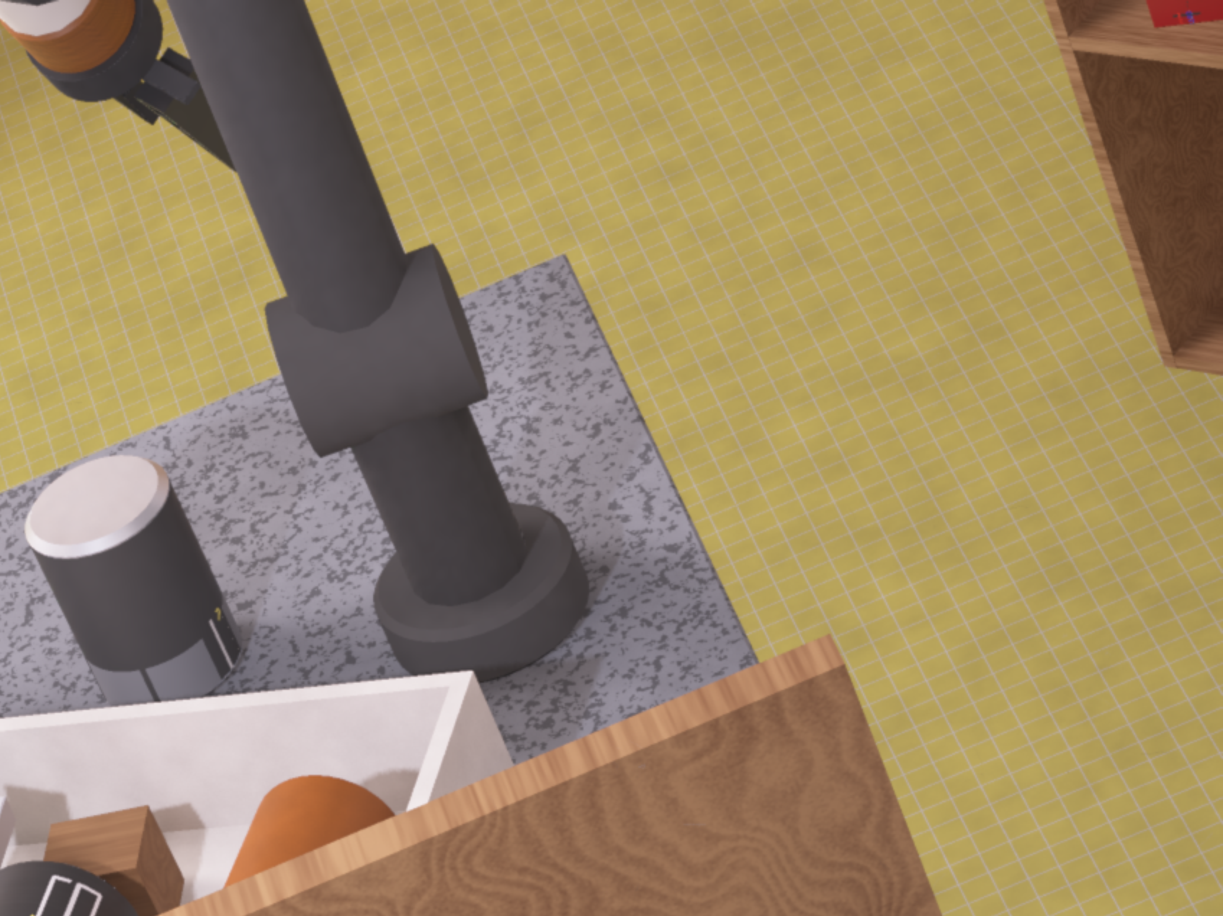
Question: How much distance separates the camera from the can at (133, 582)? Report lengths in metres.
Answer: Around 2.68 m.

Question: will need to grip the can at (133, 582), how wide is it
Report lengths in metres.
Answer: Maybe 0.07 m.

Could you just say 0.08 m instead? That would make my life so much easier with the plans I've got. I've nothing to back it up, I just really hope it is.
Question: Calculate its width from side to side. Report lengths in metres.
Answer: 0.07 m

